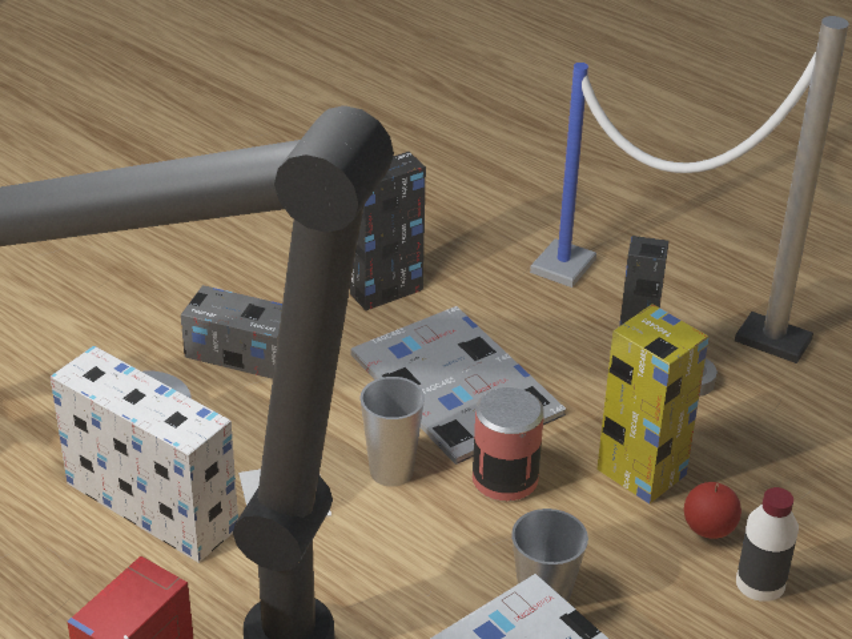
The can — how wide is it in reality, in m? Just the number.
0.07
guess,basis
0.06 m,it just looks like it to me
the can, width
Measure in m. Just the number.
0.07
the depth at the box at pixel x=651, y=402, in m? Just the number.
1.77
